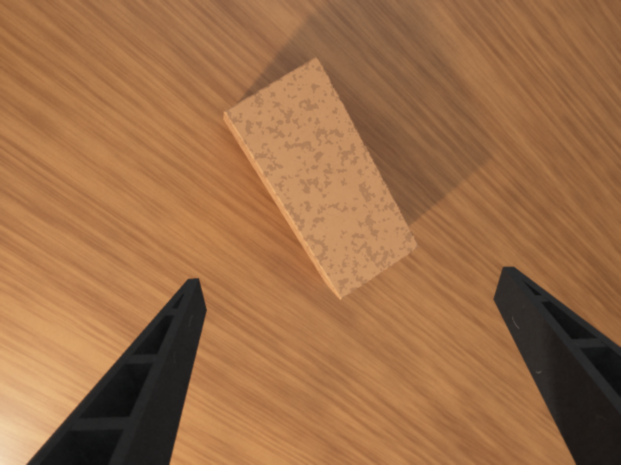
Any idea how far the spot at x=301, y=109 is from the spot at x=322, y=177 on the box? 1.4 inches
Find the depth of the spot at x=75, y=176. 8.5 inches
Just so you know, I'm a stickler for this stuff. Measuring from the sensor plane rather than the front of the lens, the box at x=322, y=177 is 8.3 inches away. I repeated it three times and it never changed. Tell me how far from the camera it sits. 8.3 inches
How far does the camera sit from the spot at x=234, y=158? 9.1 inches
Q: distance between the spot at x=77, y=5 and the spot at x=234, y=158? 4.3 inches
